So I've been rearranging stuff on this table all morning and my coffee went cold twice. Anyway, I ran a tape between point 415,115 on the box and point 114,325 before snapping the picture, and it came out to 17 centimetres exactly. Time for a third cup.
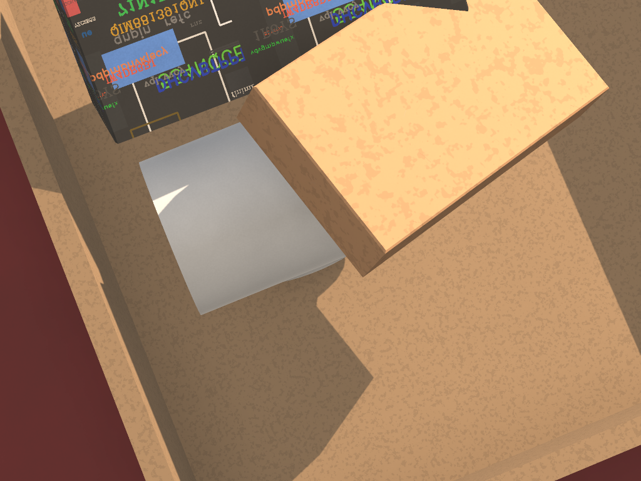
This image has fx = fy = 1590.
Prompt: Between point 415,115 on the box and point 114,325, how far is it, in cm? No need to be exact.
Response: It's 17 centimetres.

